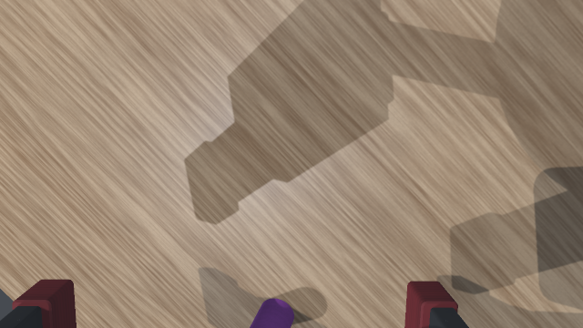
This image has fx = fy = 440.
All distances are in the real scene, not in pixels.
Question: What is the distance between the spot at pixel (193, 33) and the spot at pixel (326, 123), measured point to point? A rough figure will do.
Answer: about 2 inches

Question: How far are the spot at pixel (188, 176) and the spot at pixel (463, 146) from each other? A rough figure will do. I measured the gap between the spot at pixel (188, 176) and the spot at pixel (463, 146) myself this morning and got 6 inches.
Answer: 6 inches

